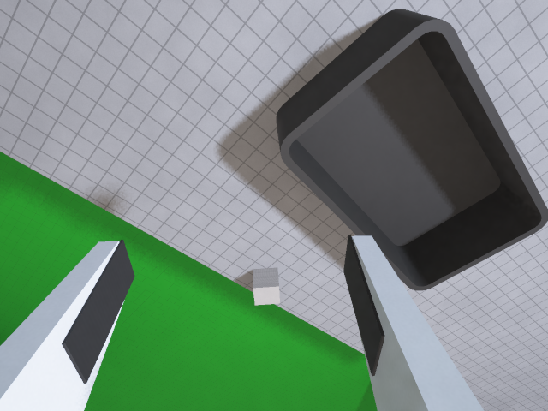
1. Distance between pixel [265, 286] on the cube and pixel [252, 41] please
237mm
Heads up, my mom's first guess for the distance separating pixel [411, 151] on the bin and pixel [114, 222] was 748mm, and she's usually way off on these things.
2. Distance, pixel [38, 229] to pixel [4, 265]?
302mm
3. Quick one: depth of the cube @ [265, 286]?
367mm
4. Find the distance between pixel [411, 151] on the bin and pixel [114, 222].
1377mm
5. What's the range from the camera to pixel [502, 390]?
579mm
